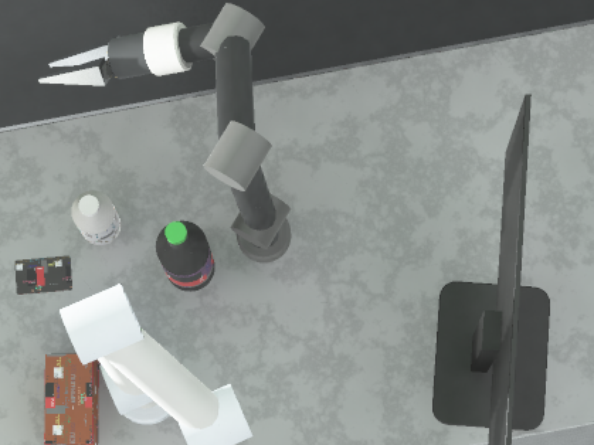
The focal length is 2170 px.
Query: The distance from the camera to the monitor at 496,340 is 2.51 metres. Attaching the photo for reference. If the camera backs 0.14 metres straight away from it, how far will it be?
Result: 2.65 metres.
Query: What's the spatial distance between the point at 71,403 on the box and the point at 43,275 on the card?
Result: 0.19 metres.
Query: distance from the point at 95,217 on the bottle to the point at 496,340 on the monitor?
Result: 0.52 metres.
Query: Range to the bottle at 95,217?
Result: 2.67 metres.
